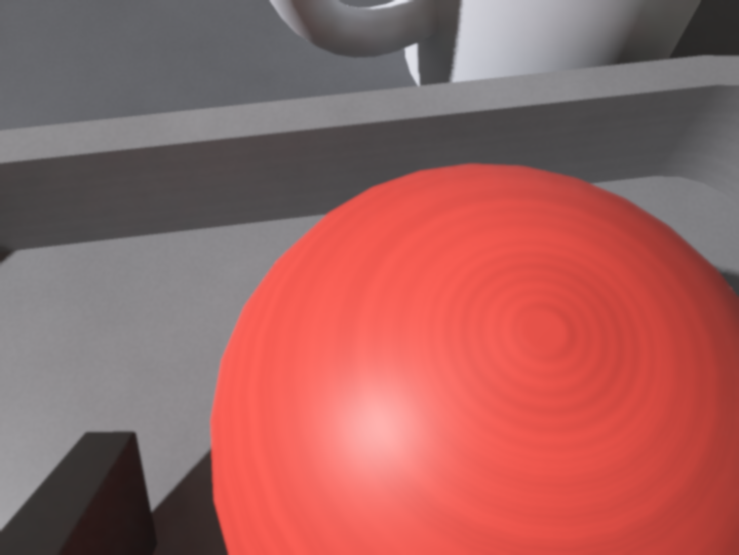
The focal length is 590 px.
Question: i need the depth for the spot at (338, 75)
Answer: 154 mm

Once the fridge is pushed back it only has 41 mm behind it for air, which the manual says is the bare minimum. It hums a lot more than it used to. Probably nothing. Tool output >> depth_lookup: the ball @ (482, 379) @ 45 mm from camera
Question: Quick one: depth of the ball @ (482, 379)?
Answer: 45 mm

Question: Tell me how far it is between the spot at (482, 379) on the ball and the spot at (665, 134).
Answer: 99 mm

